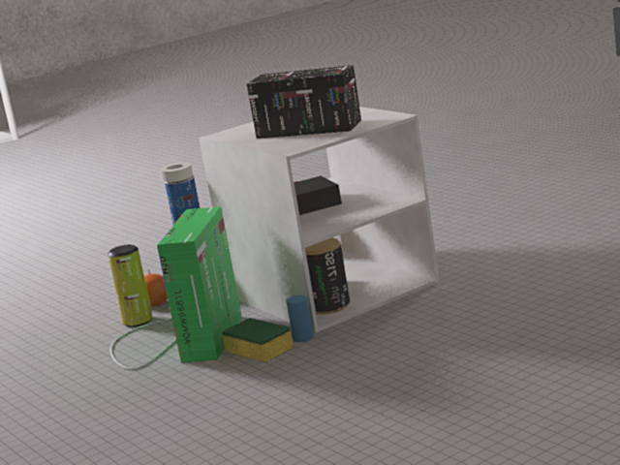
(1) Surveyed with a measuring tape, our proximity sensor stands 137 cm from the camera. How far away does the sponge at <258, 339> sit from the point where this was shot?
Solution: Approx. 189 cm.
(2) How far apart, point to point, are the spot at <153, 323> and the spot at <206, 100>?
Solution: Approx. 193 cm.
